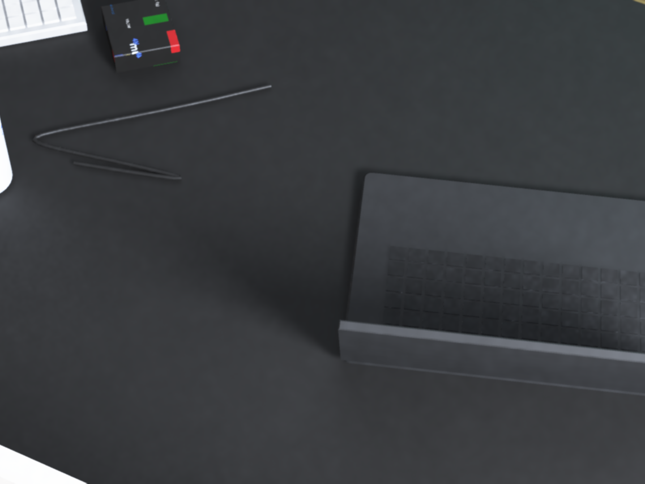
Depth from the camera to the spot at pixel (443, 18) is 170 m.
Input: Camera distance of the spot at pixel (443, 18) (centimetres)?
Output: Roughly 168cm. The 170 m figure must have the wrong number or unit.
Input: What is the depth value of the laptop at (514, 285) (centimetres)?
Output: 145cm
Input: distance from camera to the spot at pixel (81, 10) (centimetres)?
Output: 165cm
